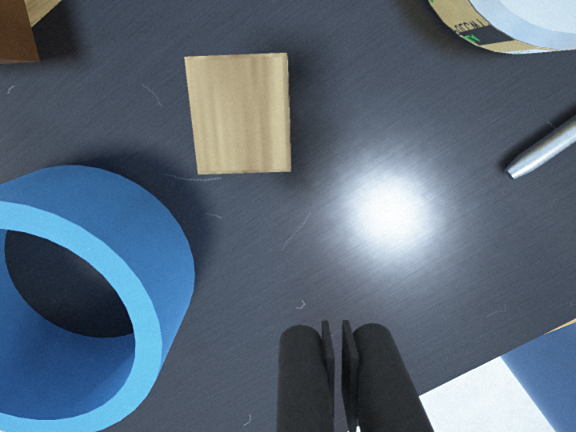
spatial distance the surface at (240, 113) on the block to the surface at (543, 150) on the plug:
11.7 cm.
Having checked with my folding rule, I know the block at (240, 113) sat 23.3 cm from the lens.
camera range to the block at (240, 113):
23.3 cm.
